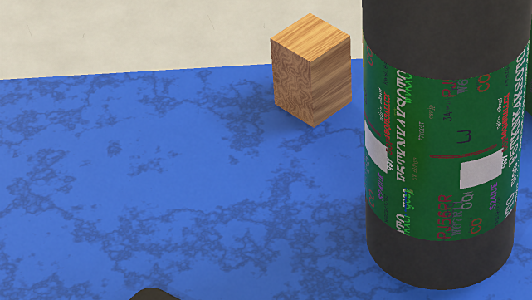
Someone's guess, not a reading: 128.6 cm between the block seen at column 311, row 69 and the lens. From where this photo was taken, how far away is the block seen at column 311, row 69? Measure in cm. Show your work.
Physical size: about 5.0 cm
Endpoints: (272, 72), (350, 67)
Size in the image = sqrt((350 - 272)^2 + (72 - 67)^2) = 78 px
Focal length: about 1510 px
Depth = focal length * physical size / size in the image = 1510 * 5.0 / 78 = 96.8 cm
